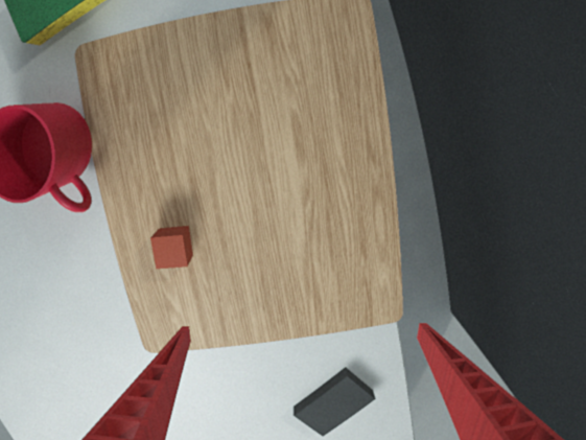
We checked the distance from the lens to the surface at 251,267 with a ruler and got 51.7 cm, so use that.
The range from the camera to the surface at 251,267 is 51.7 cm.
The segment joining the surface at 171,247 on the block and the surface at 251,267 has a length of 10.3 cm.
